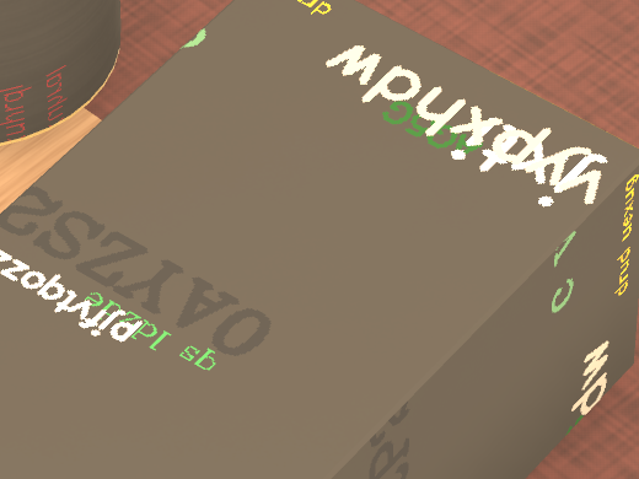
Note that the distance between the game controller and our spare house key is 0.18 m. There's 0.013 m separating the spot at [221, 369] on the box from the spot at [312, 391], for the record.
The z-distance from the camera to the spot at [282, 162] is 0.714 m.
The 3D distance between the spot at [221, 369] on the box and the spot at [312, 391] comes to 0.013 m.
